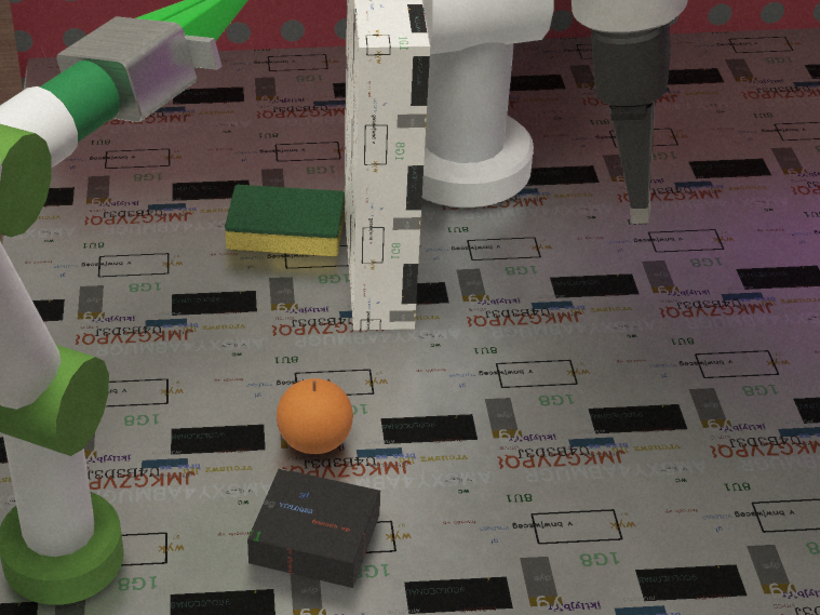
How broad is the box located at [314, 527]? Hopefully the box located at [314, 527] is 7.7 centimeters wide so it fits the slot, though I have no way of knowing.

8.5 centimeters.

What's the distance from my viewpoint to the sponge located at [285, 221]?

140.1 centimeters.

